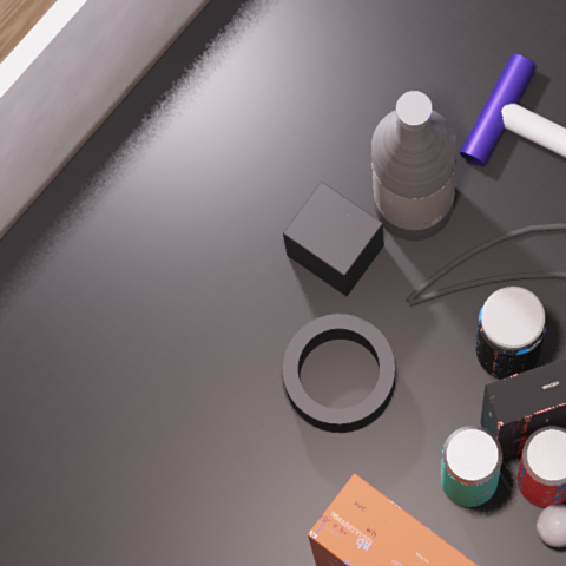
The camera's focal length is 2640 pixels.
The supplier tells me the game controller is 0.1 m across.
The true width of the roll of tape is 0.1 m.
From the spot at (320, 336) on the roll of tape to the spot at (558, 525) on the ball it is 0.28 m.
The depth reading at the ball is 2.41 m.
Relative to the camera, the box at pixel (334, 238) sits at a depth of 2.43 m.
